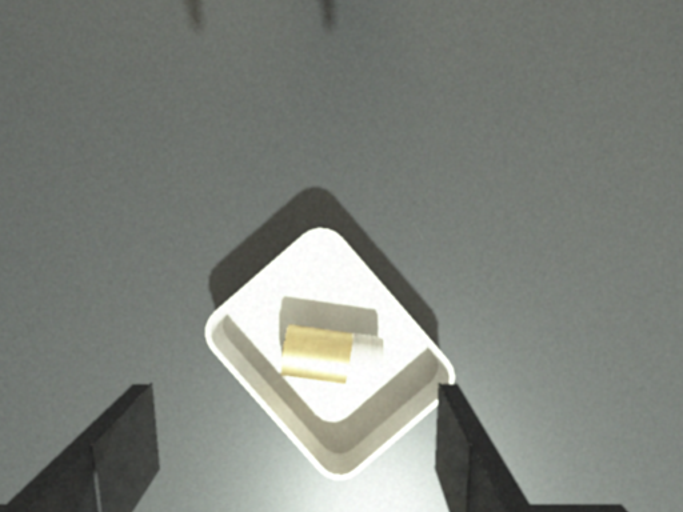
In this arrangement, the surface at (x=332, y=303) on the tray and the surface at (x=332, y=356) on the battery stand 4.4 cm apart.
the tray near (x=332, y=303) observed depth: 30.9 cm
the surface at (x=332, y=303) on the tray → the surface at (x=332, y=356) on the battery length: 4.4 cm
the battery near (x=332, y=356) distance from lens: 27.6 cm
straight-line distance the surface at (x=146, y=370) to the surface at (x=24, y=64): 21.7 cm
